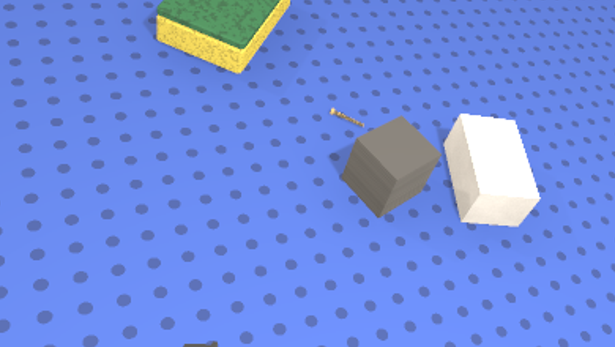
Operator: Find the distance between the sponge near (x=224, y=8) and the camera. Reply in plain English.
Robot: Roughly 41.7 centimetres from the viewpoint.
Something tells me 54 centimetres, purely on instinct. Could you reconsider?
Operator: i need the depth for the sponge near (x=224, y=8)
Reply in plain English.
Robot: Its depth is about 41.7 centimetres.
